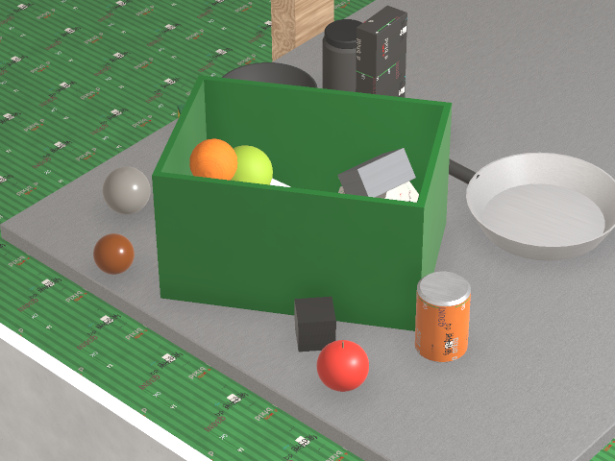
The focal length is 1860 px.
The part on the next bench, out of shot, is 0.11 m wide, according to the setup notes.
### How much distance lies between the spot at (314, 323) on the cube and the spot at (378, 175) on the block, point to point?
0.24 m.

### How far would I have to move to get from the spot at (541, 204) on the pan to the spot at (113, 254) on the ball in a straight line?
0.67 m.

